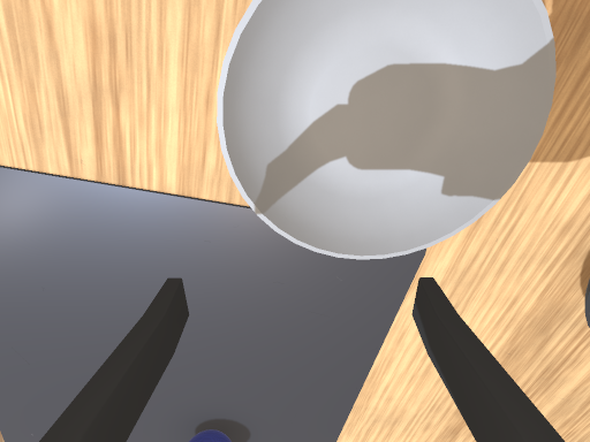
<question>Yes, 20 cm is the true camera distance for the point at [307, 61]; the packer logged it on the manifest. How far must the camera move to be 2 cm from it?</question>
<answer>18 cm</answer>
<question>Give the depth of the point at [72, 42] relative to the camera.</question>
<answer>Approx. 20 cm</answer>
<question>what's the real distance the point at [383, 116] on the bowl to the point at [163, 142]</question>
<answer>Approx. 14 cm</answer>
